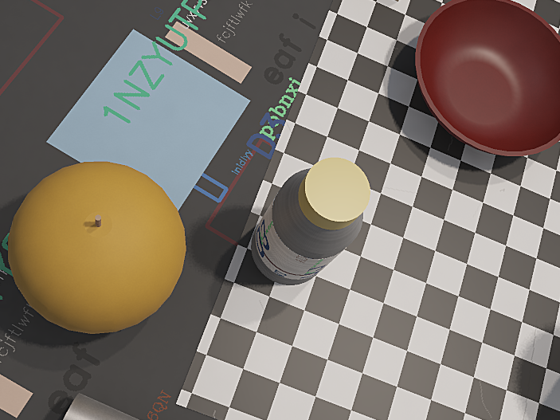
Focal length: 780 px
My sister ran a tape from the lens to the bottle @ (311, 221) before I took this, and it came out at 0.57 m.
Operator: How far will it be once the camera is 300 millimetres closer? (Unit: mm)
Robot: 270
